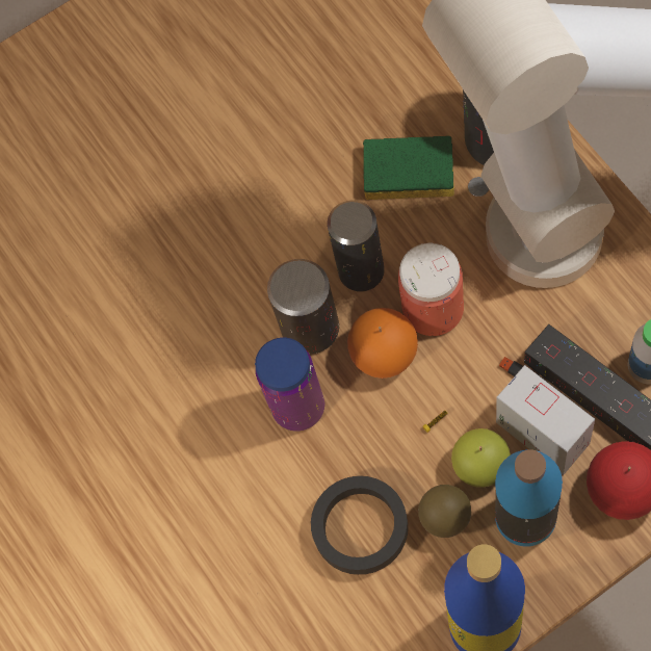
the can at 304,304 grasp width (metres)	0.06
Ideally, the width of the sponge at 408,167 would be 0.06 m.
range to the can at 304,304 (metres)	1.59
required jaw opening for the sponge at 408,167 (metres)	0.1
